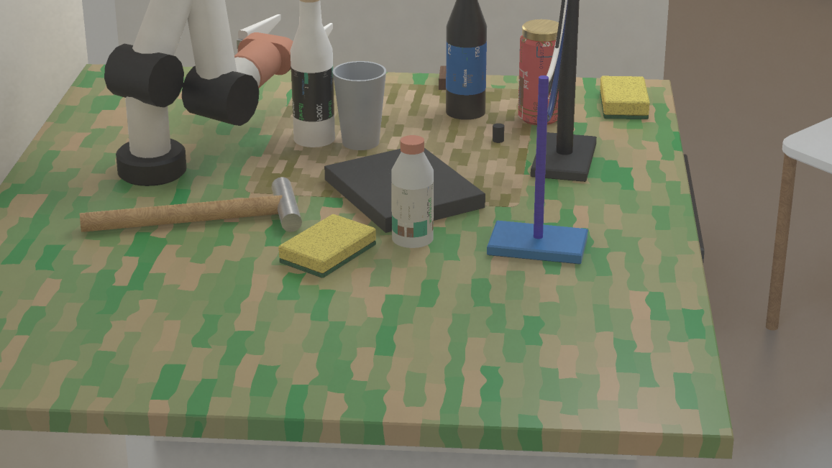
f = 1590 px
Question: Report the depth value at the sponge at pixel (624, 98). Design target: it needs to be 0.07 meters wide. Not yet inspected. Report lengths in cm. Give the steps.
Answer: Physical size ~ 7.1 cm
Endpoints: (600, 97), (648, 97)
Size in the image = 648 - 600 = 48 px
Distance = focal length * physical size / size in the image = 1590 * 7.1 / 48 = 235.2 cm
